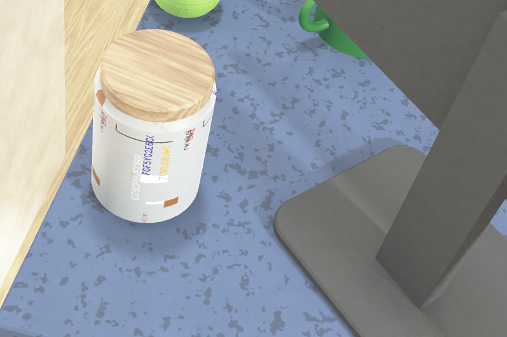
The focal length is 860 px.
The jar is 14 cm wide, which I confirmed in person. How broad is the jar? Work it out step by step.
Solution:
Physical span ≈ 14.0 cm (given)
No estimate is needed, so the answer is 14.0 cm.
